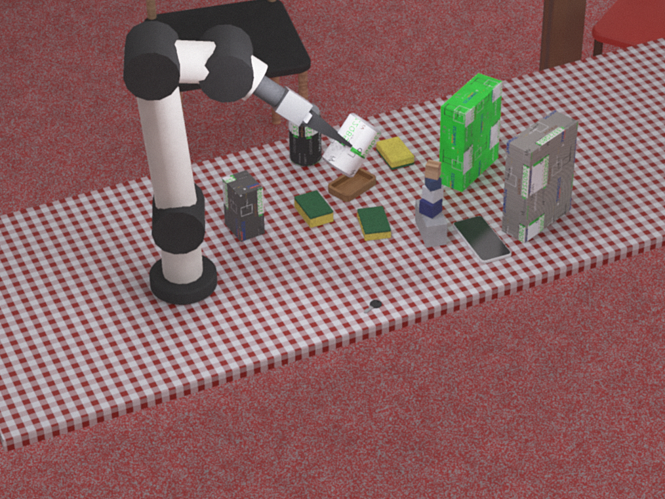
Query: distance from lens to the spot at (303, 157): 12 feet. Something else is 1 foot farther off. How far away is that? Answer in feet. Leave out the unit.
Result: 13
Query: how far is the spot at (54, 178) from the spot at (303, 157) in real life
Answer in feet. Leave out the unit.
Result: 5.2
